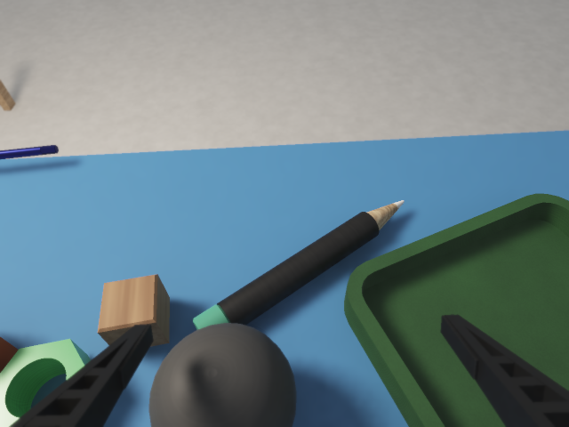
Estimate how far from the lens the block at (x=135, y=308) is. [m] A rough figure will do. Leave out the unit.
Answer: 0.18
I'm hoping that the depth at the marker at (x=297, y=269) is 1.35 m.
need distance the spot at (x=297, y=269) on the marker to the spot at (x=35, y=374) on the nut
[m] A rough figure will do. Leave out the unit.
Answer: 0.13
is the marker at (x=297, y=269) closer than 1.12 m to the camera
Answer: Yes.
